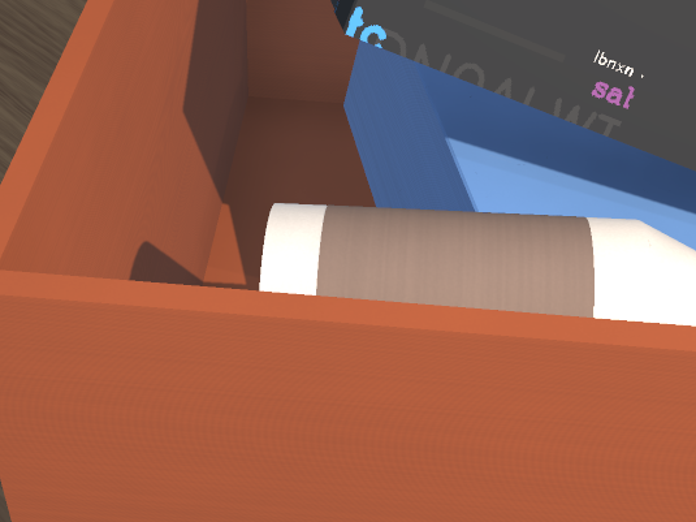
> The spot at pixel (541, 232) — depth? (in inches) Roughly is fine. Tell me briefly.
Maybe 12 inches.
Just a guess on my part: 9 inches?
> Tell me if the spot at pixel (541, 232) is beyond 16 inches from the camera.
no
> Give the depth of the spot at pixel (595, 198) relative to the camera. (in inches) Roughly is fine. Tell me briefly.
Approximately 16 inches.
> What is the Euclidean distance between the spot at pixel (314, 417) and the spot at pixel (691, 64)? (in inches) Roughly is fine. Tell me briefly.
It comes to 7 inches.
